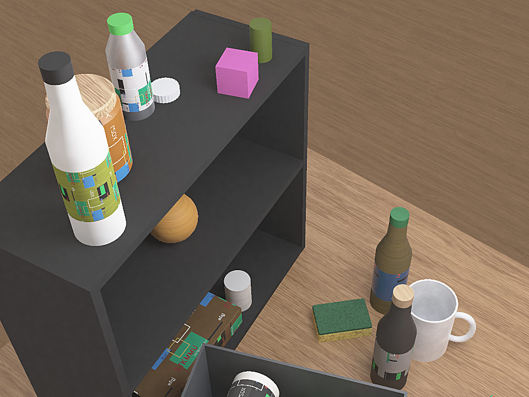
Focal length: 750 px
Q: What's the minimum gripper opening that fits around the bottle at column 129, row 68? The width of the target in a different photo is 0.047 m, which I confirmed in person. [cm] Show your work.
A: Distance ≈ 94.3 cm
Edges: (109, 70), (147, 62)
Size in pixels = sqrt((147 - 109)^2 + (70 - 62)^2) = 39 px
Real size = distance * size in pixels / focal length = 94.3 * 39 / 750 = 4.9 cm
